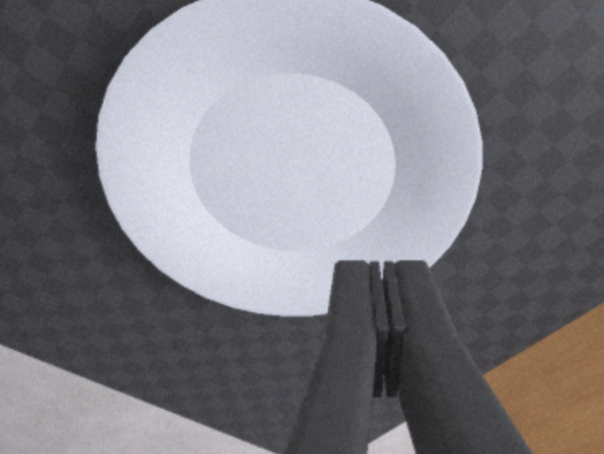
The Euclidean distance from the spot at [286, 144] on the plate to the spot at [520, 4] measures 14 cm.
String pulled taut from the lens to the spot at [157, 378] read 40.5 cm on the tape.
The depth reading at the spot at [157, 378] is 40.5 cm.
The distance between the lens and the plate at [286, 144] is 26 cm.
